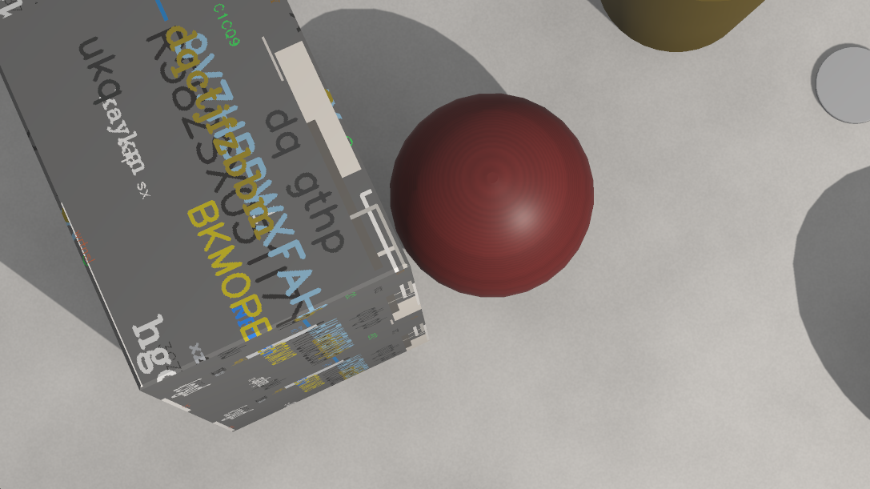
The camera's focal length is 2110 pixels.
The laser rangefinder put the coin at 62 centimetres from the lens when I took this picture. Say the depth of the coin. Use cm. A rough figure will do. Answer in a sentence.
That's given as 62 centimetres.

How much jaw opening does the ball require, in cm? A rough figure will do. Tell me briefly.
6 centimetres wide.

